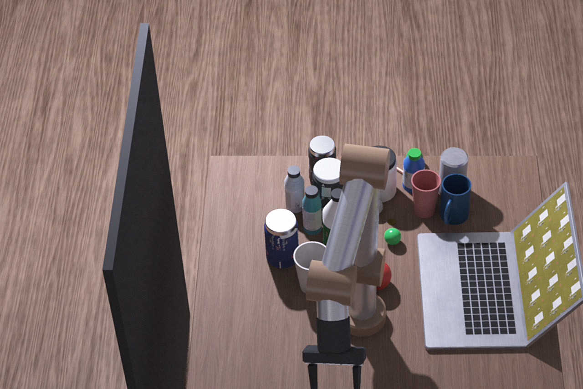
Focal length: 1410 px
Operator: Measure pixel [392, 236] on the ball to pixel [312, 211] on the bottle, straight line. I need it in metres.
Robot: 0.2 meters
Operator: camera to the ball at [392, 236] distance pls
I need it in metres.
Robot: 3.29 meters
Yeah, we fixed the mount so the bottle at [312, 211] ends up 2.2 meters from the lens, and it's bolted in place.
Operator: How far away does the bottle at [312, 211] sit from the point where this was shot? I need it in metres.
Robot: 2.2 meters
